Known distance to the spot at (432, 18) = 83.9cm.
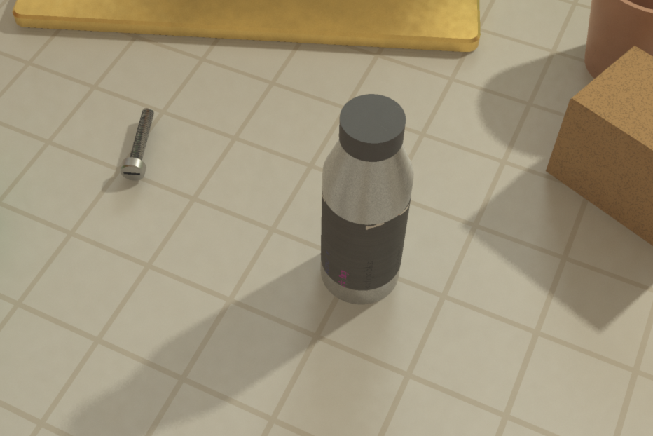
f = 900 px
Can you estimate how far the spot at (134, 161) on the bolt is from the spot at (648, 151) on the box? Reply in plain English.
It comes to 39.2cm.
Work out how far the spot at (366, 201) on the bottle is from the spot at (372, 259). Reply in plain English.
I get 6.5cm.
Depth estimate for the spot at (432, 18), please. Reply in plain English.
From what you told me, 83.9cm.
